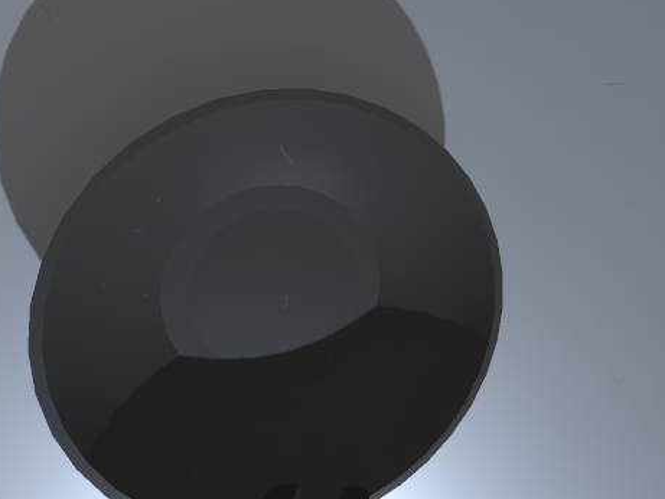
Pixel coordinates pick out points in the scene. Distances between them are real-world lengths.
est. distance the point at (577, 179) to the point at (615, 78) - 2in.
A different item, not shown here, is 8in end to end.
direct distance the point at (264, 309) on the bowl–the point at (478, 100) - 4in.
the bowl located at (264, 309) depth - 9in.
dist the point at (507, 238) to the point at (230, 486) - 5in.
